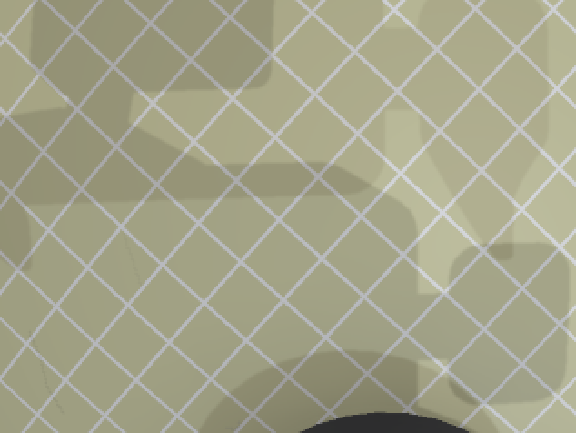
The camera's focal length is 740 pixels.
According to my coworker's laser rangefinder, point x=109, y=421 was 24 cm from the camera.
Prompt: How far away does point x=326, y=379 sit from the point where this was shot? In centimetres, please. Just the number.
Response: 23.3

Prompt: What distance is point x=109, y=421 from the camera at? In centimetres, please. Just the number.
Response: 24

